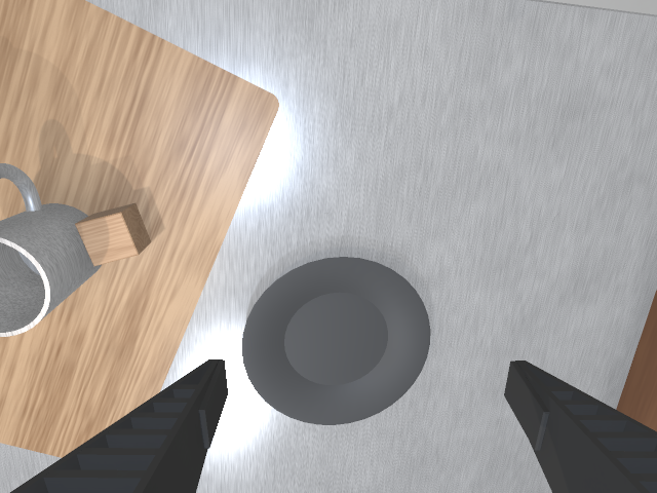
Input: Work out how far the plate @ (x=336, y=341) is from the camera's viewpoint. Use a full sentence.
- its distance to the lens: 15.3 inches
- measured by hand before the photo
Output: The range from the camera to the plate @ (x=336, y=341) is 15.3 inches.
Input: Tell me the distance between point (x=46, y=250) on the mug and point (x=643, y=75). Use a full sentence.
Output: The vector from point (x=46, y=250) on the mug to point (x=643, y=75) has a length of 18.8 inches.
